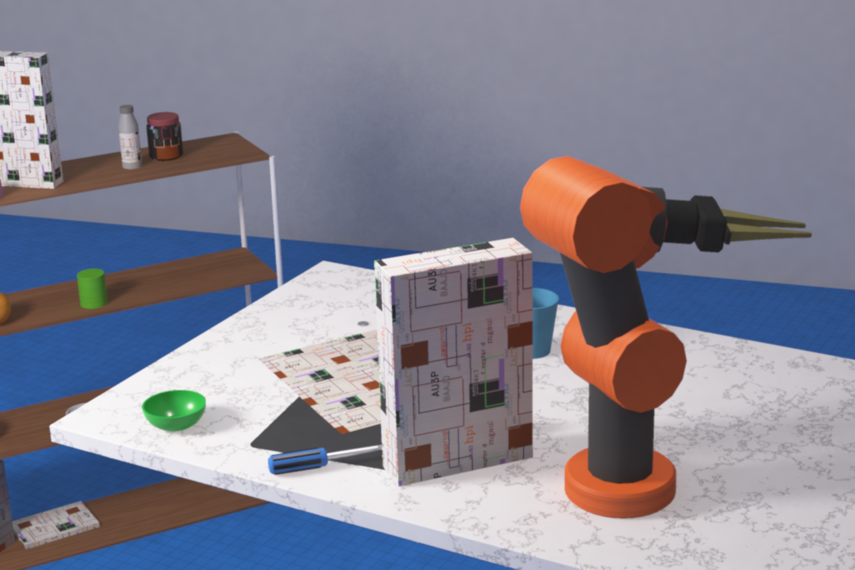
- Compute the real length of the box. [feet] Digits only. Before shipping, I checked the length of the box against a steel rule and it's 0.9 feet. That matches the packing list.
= 0.9
